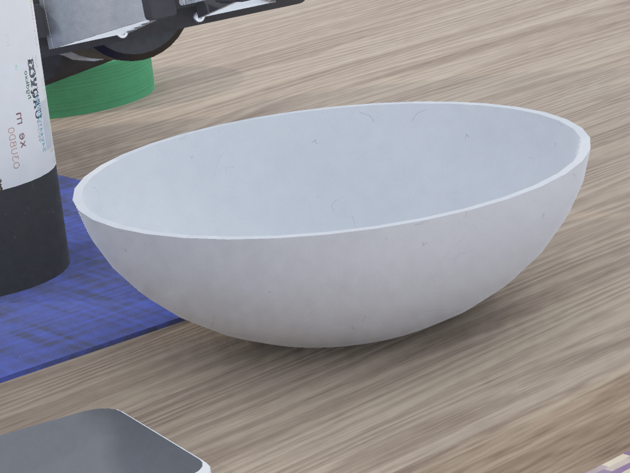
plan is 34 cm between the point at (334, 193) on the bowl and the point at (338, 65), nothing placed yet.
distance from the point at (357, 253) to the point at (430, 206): 14.7 cm.
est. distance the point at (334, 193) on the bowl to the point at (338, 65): 36.6 cm.
